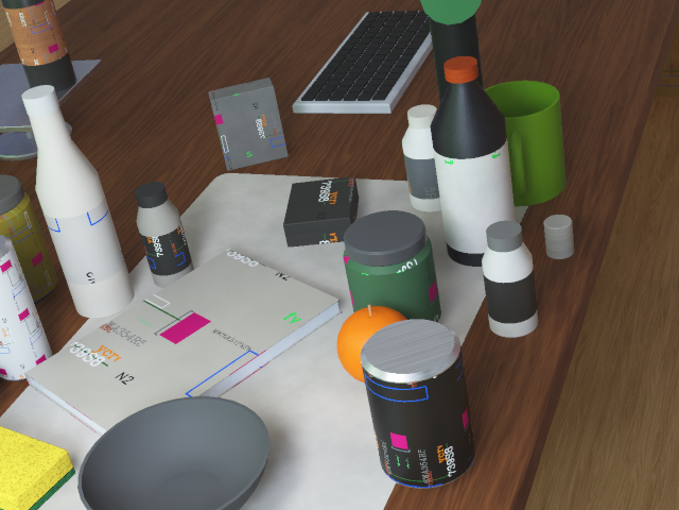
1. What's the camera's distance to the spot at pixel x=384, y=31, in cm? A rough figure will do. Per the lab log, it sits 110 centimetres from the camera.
110 centimetres
